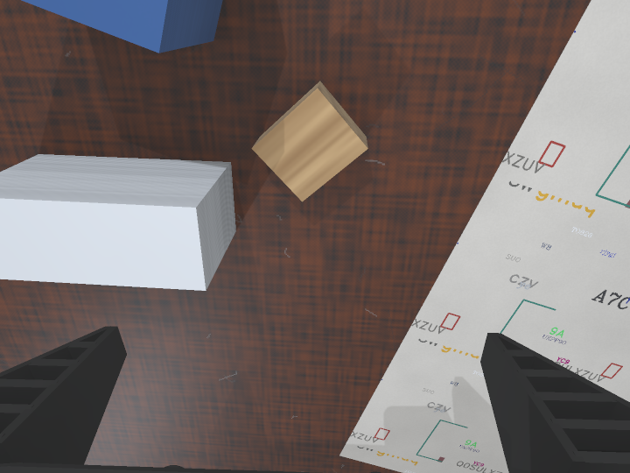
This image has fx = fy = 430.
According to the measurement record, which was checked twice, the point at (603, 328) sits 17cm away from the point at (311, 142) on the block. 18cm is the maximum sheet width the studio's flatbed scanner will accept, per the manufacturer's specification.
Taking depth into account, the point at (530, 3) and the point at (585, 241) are 10cm apart.
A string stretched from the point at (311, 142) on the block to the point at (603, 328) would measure 17cm.
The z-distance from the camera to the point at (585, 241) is 19cm.
